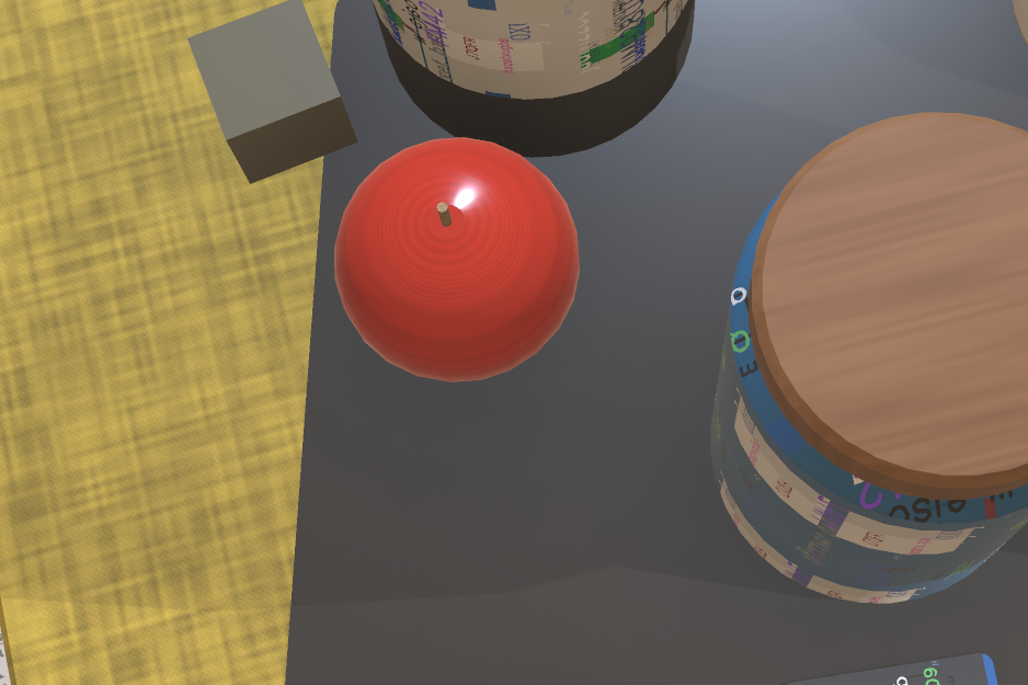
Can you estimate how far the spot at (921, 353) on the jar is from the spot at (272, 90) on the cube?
Between the spot at (272, 90) on the cube and the spot at (921, 353) on the jar, the distance is 20.7 centimetres.
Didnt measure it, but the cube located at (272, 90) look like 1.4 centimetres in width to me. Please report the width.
The cube located at (272, 90) measures 3.2 centimetres across.
